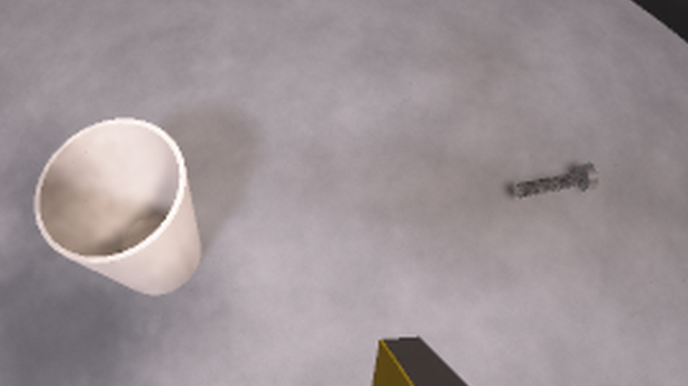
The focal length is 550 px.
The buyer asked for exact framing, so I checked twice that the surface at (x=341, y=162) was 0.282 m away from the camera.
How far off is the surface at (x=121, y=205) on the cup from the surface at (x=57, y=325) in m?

I get 0.069 m.

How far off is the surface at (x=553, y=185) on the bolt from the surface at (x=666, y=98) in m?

0.122 m

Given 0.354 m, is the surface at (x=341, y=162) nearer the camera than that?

yep

